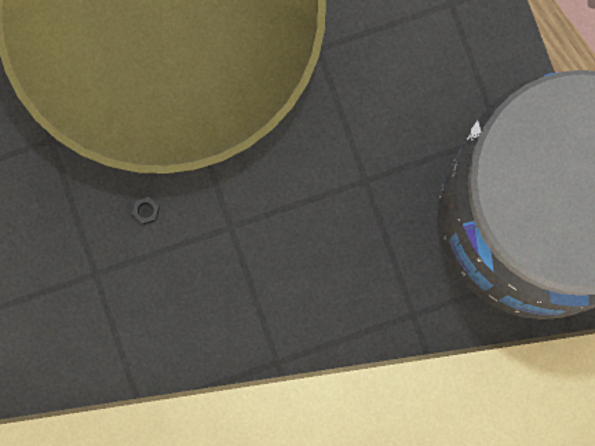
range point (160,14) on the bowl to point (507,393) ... 209 millimeters
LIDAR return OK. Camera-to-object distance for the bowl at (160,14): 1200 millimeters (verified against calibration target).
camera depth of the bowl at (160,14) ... 1200 millimeters
